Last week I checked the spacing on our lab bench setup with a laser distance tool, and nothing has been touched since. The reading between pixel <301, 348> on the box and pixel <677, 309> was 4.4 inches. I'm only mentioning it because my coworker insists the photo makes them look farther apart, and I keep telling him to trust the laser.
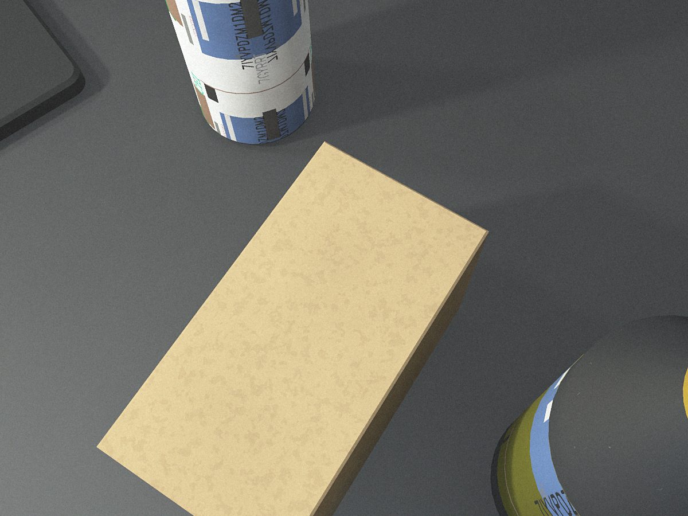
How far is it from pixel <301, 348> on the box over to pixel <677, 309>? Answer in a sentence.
That's given as 4.4 inches.

